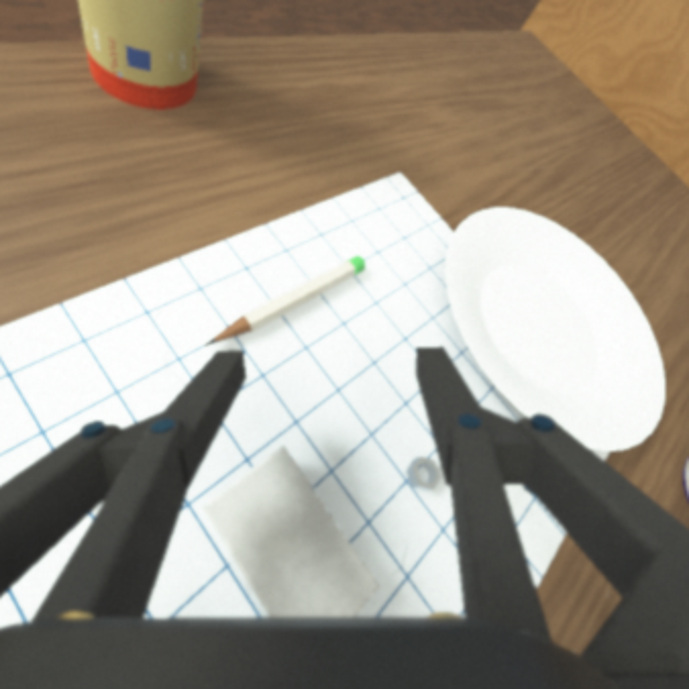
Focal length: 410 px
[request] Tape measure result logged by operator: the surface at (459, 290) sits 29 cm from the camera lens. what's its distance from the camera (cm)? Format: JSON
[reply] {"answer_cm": 29}
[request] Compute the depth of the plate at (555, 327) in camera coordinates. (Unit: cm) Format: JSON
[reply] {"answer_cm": 33.5}
